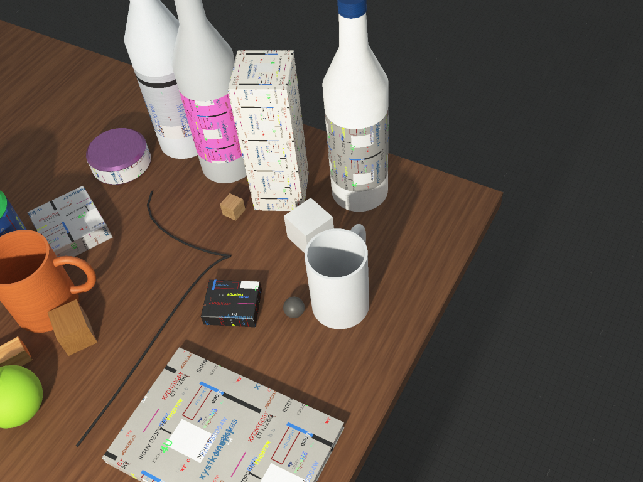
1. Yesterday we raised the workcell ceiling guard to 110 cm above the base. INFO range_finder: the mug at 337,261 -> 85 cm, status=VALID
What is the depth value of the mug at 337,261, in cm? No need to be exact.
85
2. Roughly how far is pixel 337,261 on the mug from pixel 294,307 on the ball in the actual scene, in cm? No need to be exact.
7
